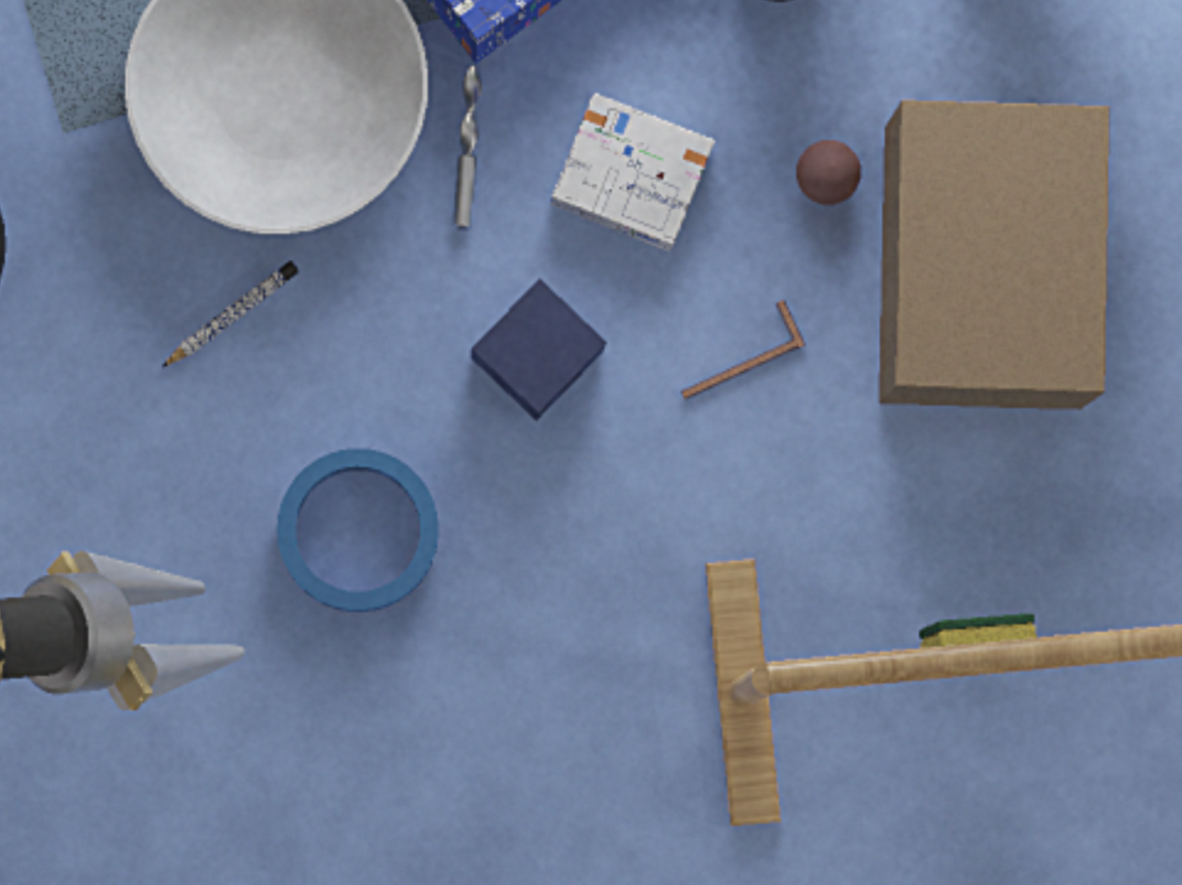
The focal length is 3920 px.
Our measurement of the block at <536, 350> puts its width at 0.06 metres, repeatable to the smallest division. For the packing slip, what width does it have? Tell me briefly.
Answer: It's 0.06 metres.
